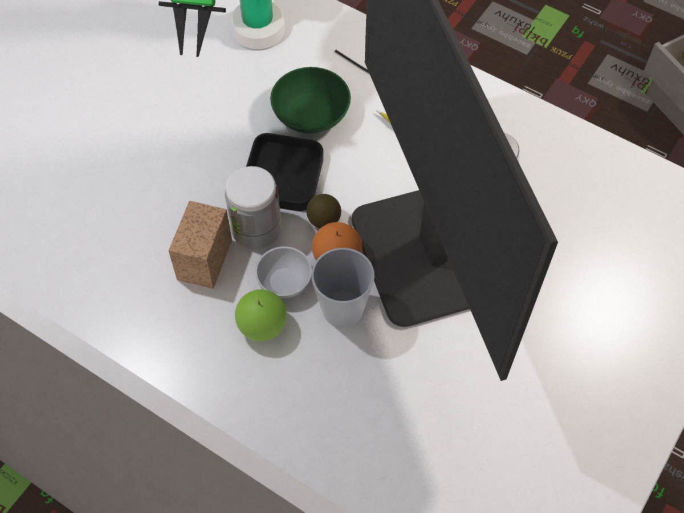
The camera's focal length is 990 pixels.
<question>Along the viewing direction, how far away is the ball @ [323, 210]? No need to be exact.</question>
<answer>Close to 5 feet.</answer>
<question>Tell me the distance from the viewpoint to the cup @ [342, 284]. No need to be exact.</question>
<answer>It's roughly 5 feet from the lens.</answer>
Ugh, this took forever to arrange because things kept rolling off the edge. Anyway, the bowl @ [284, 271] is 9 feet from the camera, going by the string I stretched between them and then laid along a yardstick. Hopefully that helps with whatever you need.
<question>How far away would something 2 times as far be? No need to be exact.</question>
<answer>It works out to 18 feet.</answer>
